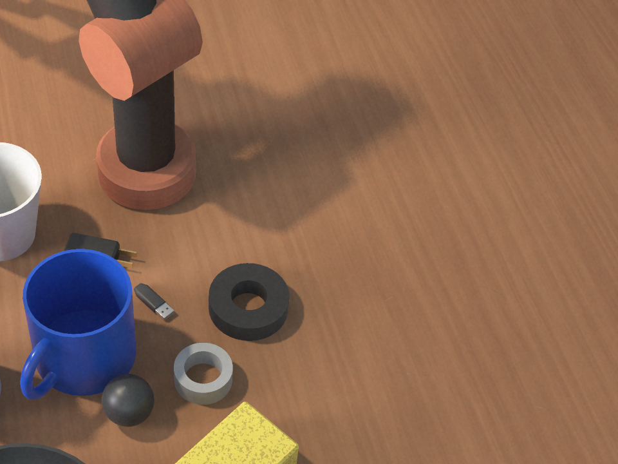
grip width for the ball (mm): 41
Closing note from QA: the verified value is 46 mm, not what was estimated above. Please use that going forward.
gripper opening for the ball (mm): 46
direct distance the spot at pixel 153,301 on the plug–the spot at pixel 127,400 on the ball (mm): 139
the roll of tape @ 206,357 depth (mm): 1134
